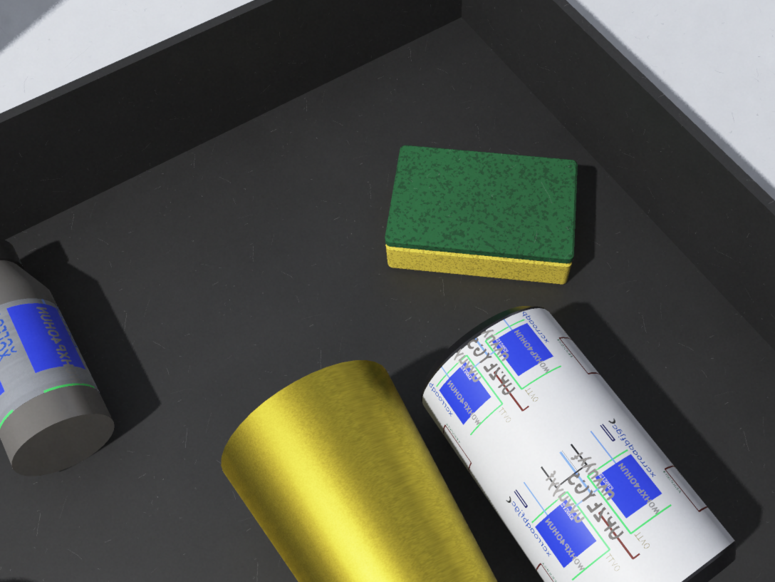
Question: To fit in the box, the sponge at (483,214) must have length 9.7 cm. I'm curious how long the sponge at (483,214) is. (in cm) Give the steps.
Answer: Depth ≈ 40.6 cm
Edges: (390, 206), (575, 222)
Span in pixels = sqrt((575 - 390)^2 + (222 - 206)^2) = 186 px
Focal length ≈ 850 px
Real span = depth * span in pixels / focal length = 40.6 * 186 / 850 = 8.9 cm
